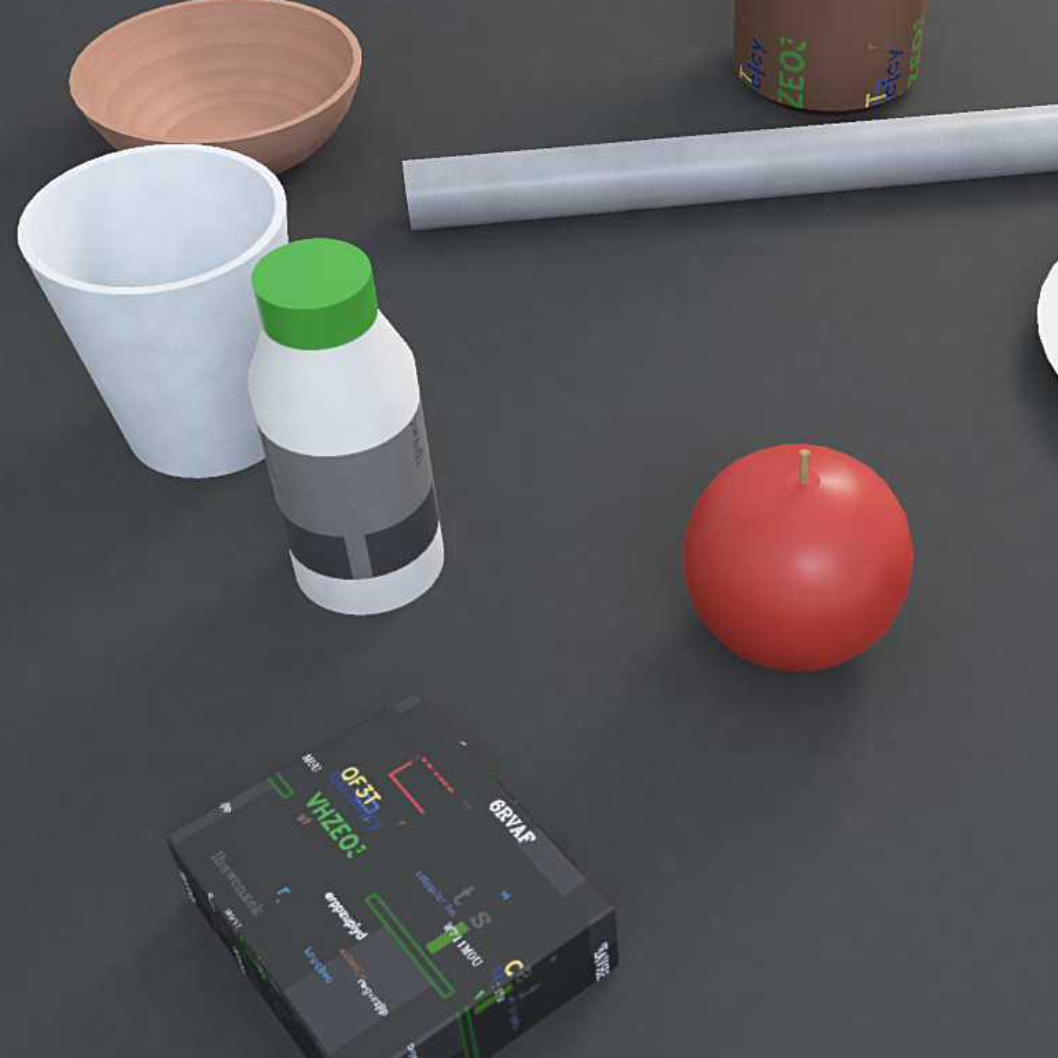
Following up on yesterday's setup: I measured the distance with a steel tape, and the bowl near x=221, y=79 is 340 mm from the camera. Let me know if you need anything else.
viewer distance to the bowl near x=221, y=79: 340 mm.
